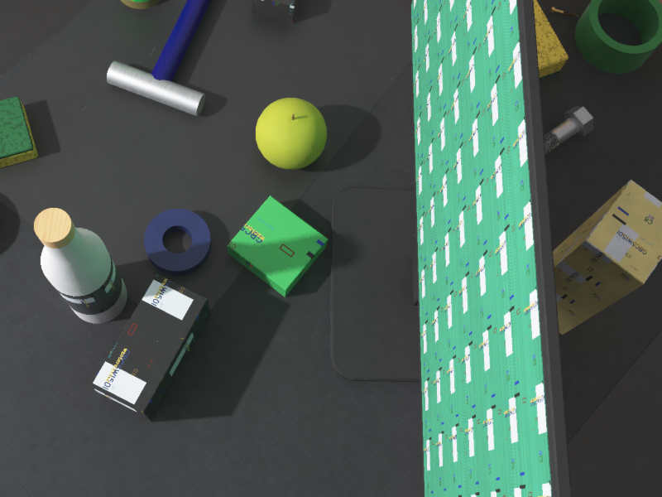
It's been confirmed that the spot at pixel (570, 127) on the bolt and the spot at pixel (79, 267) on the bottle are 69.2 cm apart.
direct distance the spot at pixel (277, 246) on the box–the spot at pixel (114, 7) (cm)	43.3
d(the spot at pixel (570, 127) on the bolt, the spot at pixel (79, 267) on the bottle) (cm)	69.2
